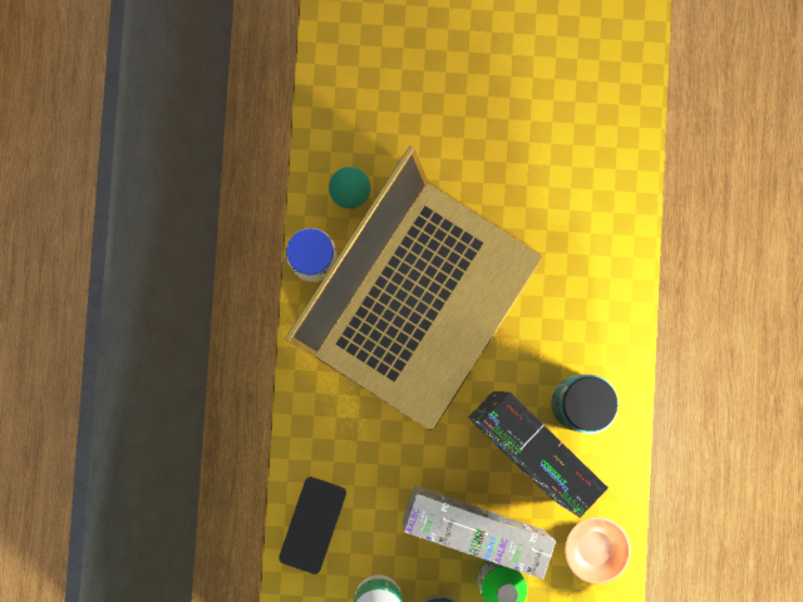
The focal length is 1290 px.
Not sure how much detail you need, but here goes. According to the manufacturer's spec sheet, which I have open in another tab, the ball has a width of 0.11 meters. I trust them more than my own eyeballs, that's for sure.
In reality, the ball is 0.11 meters wide.
